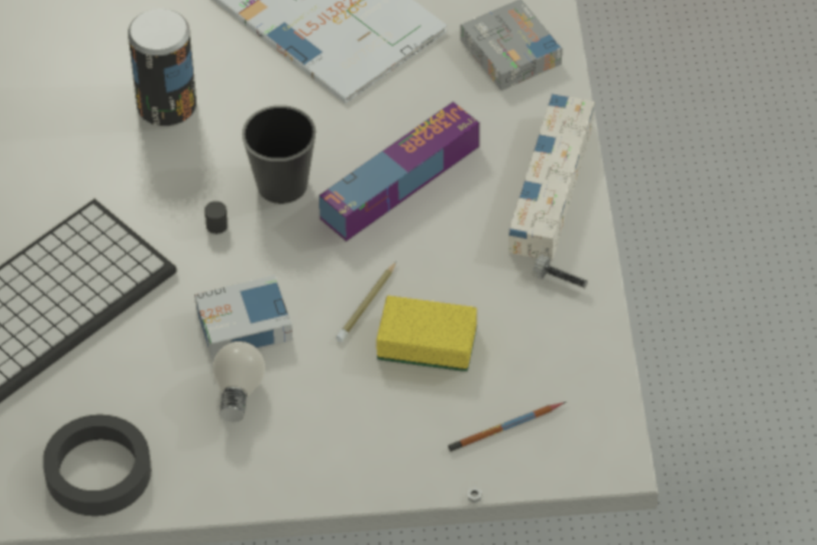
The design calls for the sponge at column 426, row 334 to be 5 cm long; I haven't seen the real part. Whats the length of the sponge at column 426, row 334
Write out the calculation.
Distance from the camera ≈ 301.3 cm
Edges: (379, 327), (474, 339)
Apparent span = √((474 − 379)² + (339 − 327)²) = 96 px
Focal length ≈ 3020 px
True span = distance from the camera × apparent span / focal length = 301.3 × 96 / 3020 = 9.6 cm
